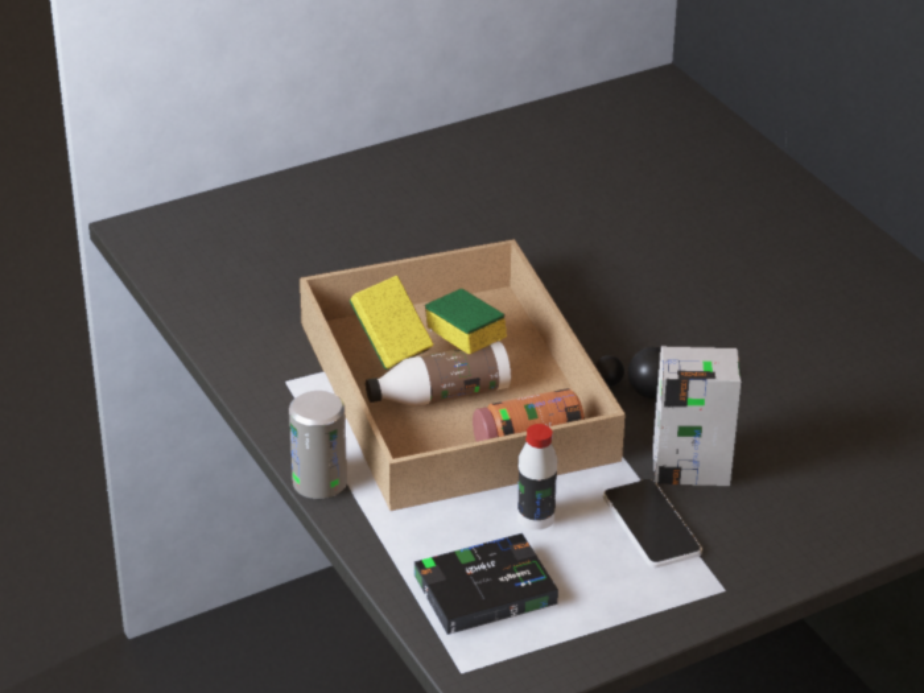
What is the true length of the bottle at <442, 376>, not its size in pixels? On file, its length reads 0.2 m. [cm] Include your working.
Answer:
Real size: about 20.0 cm (given)
So the length is 20.0 cm.
